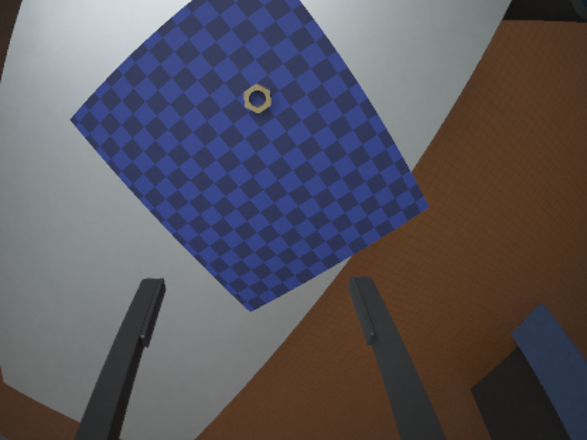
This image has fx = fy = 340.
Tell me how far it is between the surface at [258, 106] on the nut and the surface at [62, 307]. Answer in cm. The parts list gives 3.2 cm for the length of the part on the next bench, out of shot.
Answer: ~44.5 cm
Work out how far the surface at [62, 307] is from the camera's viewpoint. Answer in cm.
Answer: 45.7 cm from the camera.
